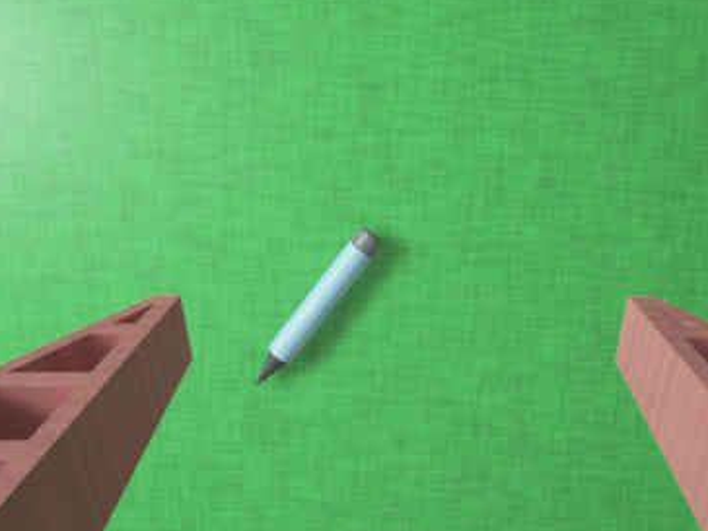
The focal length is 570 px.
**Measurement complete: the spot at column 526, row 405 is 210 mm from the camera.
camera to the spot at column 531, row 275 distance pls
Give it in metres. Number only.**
0.201

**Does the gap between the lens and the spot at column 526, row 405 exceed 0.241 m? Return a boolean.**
false

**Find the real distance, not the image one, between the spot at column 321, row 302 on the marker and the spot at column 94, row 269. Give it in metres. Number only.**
0.08

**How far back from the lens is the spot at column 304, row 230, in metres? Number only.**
0.201

